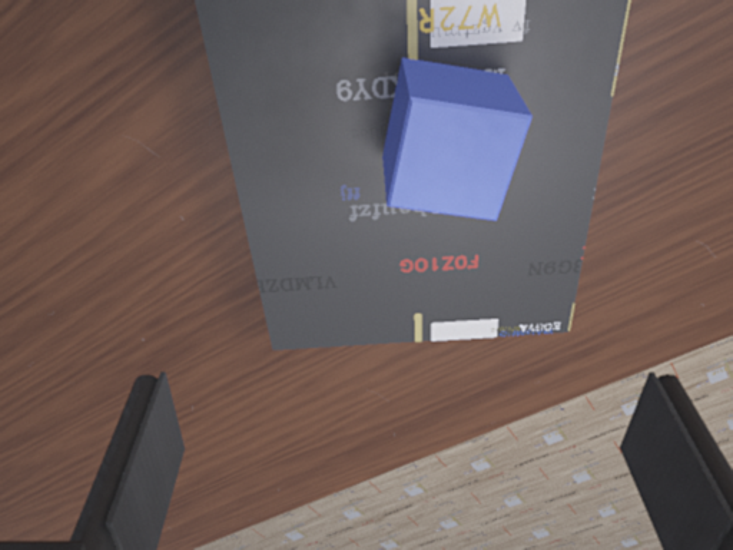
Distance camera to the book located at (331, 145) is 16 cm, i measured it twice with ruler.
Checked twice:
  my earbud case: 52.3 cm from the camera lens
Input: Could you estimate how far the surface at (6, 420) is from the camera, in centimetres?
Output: 24.1
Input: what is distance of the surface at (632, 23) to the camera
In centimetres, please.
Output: 15.4
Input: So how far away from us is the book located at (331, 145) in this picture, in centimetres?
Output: 16
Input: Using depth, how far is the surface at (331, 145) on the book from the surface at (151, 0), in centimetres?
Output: 5.6
